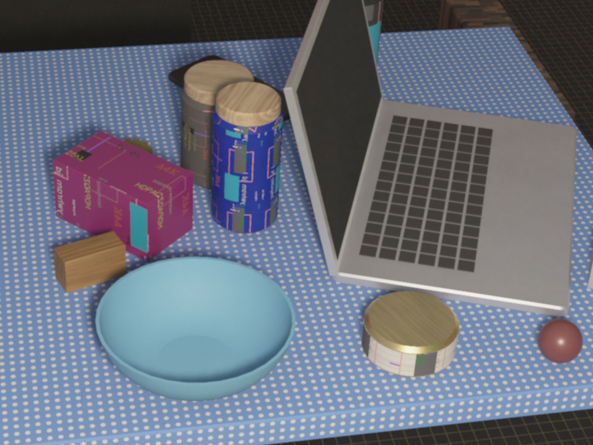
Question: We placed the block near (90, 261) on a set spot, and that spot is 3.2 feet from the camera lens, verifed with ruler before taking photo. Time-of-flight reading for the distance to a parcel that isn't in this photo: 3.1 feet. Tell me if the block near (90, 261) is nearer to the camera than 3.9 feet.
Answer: yes

